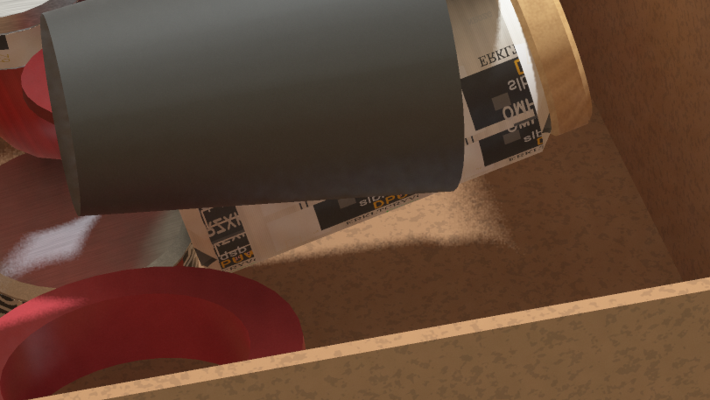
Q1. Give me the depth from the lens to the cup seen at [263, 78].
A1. 83.9 cm

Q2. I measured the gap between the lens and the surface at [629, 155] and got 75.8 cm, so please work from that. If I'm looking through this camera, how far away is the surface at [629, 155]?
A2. 75.8 cm

